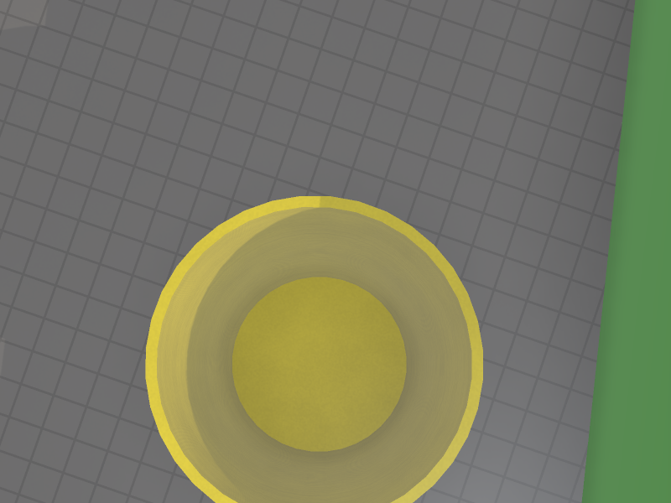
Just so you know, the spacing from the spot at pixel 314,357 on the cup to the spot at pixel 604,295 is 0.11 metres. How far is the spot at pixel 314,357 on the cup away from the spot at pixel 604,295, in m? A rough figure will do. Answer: 0.11
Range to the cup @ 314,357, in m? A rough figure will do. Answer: 0.67
